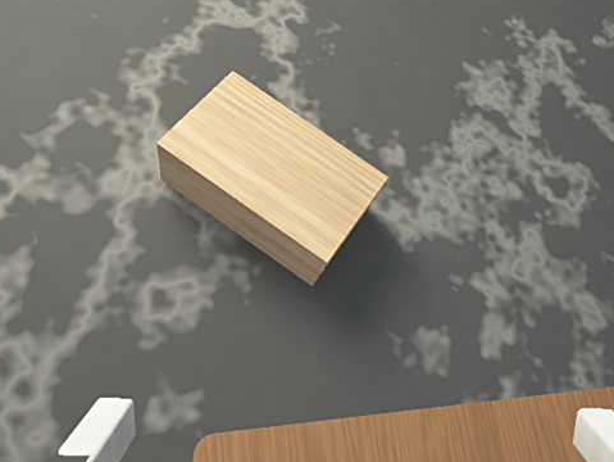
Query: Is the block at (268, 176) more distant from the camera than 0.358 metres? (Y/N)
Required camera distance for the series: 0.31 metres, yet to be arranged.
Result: N
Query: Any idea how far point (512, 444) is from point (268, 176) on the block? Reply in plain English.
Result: It comes to 0.159 metres.
